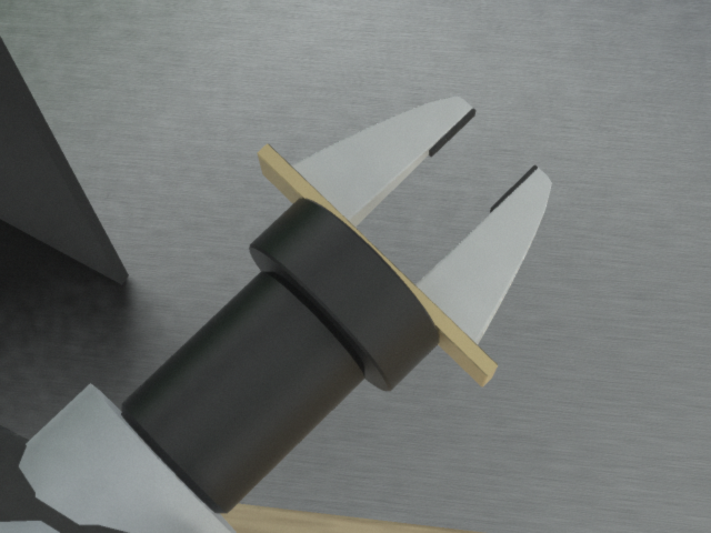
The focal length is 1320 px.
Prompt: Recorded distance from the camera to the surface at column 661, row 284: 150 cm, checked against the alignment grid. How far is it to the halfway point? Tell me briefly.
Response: Going by the figure you gave, it's 75 cm.

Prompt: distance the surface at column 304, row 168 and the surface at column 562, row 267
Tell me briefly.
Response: It comes to 105.9 cm.

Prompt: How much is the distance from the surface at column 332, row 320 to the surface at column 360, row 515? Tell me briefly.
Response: It comes to 98.7 cm.

